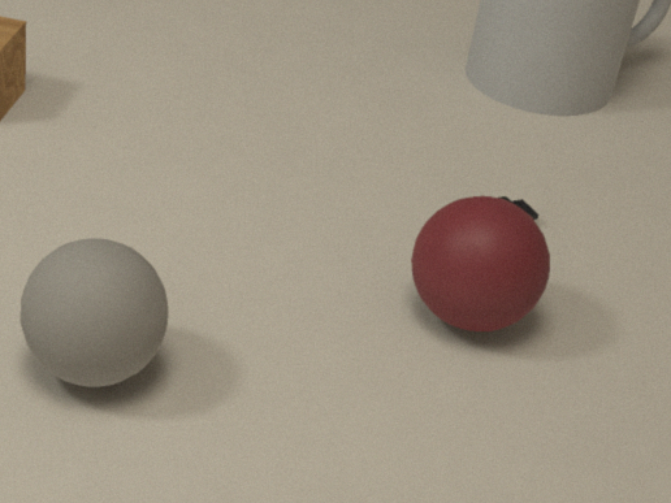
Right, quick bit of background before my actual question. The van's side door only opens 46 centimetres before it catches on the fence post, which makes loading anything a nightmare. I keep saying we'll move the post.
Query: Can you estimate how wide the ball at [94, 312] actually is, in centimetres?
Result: Roughly 5.5 centimetres.
